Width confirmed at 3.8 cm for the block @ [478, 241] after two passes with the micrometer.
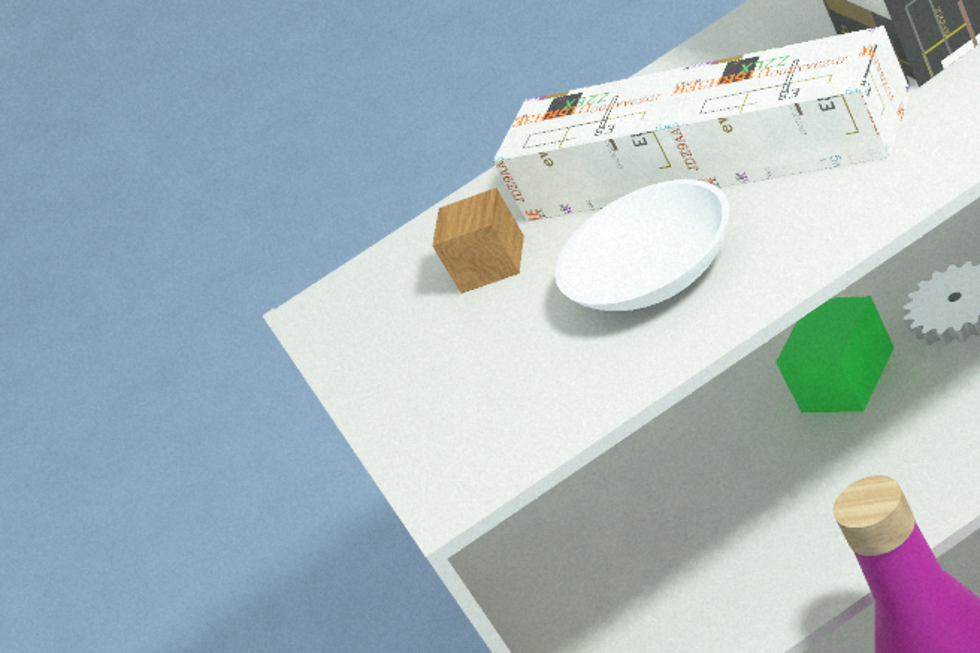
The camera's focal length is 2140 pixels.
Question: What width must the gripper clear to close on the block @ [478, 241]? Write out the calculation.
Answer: Actual size = 3.8 cm (your figure)
Answer: 3.8 cm
